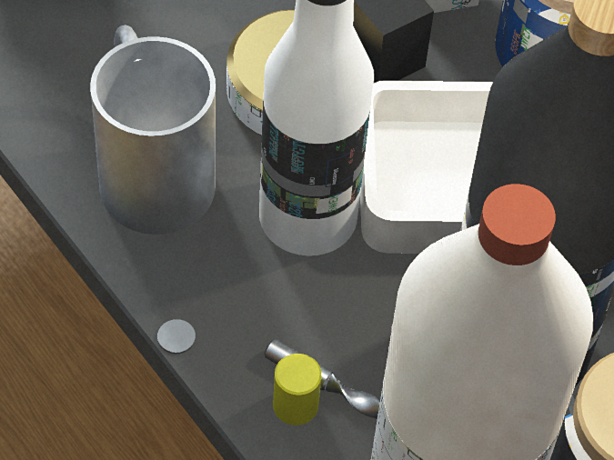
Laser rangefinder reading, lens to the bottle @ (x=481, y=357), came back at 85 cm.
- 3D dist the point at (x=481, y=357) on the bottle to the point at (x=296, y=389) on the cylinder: 26 cm.
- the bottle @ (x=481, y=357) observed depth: 85 cm.
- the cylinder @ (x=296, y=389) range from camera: 109.3 cm.
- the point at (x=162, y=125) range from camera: 122 cm.
